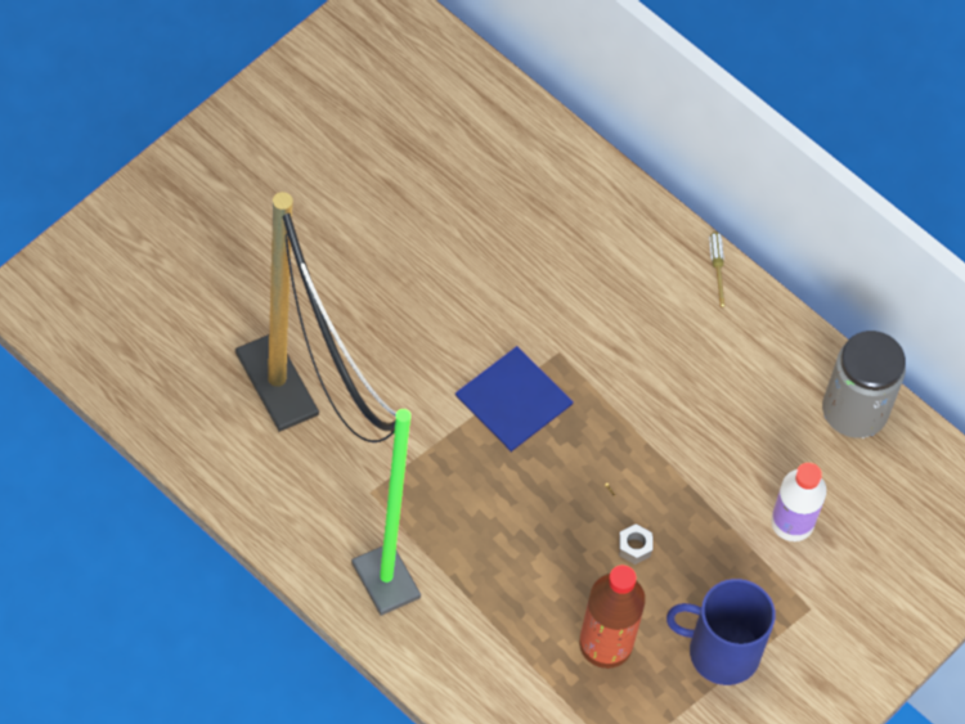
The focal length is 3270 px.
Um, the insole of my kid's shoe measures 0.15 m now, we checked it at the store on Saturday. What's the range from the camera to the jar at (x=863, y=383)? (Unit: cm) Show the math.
True size ≈ 8.2 cm
Edges: (831, 373), (896, 394)
Size in pixels = √((896 − 831)² + (394 − 373)²) = 68 px
Distance = focal length × true size / size in pixels = 3270 × 8.2 / 68 = 394.3 cm
